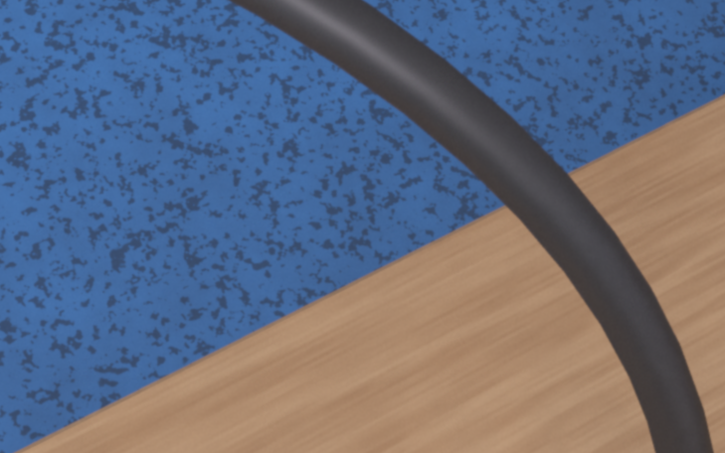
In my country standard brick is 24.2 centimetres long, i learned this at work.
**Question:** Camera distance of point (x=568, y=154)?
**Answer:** approx. 145.6 centimetres

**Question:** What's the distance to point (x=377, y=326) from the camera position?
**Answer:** approx. 59.9 centimetres

